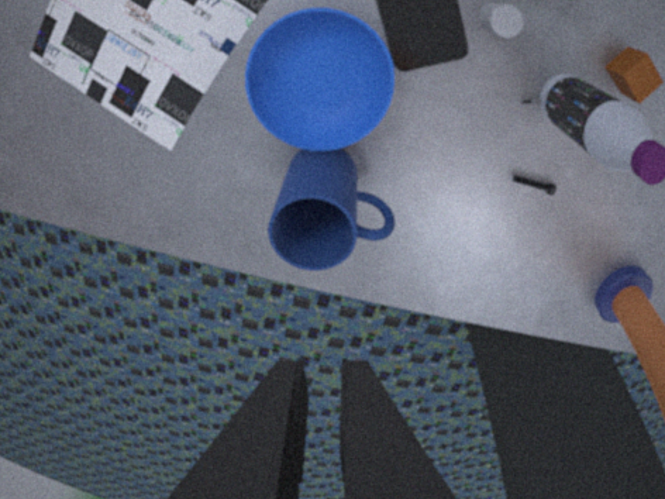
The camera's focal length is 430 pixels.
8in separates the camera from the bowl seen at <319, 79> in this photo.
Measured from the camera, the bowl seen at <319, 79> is 8in away.
